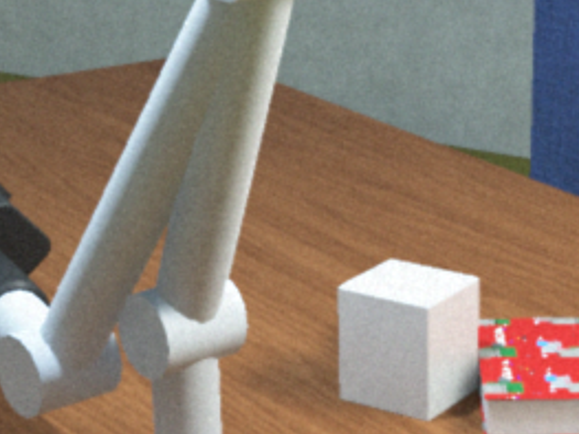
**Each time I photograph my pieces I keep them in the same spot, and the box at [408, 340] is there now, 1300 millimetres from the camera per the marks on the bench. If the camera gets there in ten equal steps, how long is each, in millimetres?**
130

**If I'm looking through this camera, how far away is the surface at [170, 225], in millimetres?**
1106

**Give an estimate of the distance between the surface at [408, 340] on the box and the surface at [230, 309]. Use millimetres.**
197

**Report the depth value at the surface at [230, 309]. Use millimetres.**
1145

